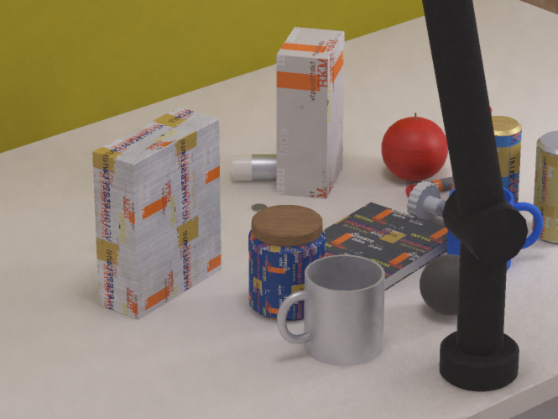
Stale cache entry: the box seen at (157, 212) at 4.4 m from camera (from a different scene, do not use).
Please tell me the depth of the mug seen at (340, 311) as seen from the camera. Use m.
2.41 m
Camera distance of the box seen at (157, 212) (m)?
2.51 m
